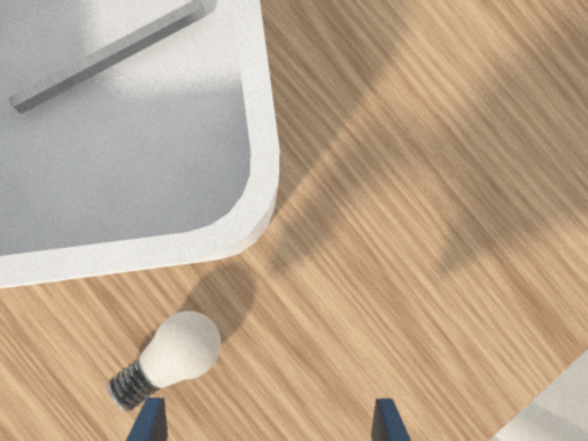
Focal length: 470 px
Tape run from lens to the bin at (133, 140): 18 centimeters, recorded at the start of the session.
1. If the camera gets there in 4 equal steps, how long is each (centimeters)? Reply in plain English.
That would be 4.5 centimeters.
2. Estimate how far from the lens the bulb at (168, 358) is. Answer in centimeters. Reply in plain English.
15.6 centimeters.
